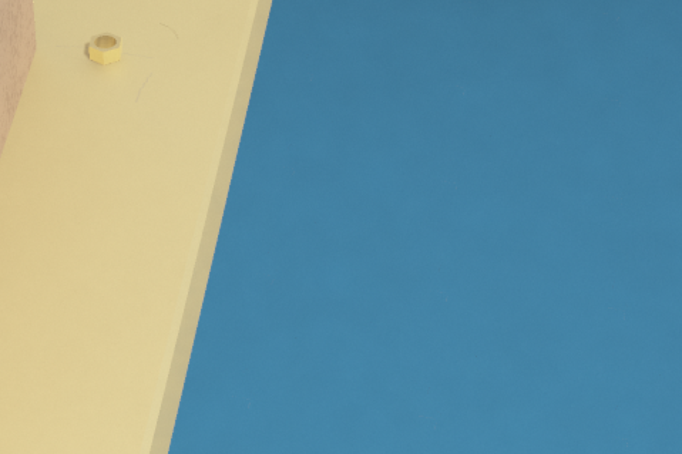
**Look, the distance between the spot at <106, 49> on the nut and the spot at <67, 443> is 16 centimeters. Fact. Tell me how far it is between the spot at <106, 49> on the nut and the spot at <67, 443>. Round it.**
16 centimeters.

